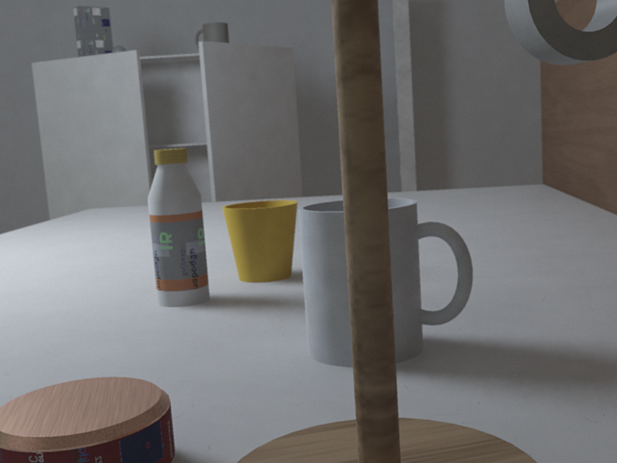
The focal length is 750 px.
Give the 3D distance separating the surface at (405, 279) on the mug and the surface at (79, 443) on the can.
246 mm.
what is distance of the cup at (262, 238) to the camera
776 mm.
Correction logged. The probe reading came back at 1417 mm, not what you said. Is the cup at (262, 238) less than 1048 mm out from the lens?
No.
